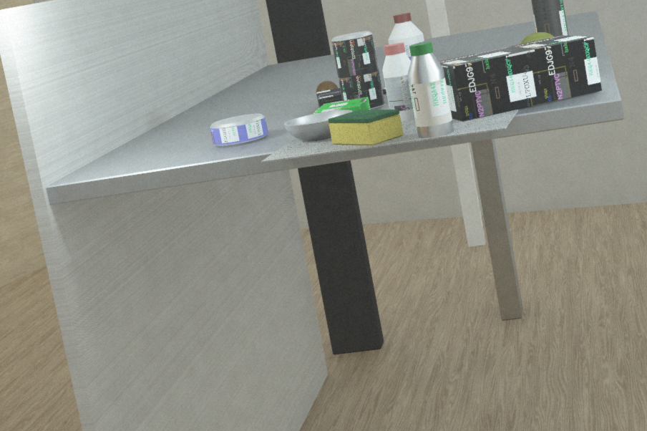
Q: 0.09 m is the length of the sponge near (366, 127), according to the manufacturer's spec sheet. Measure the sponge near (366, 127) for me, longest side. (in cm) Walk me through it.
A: Real size = 9.0 cm (from the question)
So the length is 9.0 cm.
